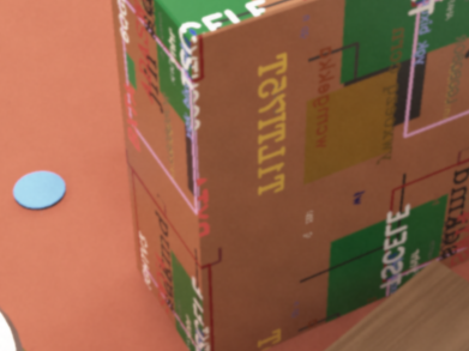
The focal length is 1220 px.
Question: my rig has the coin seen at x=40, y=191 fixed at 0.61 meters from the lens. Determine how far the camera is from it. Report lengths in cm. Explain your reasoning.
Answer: Depth ≈ 61.0 cm, as given
There's nothing to calculate: the depth is 61.0 cm.
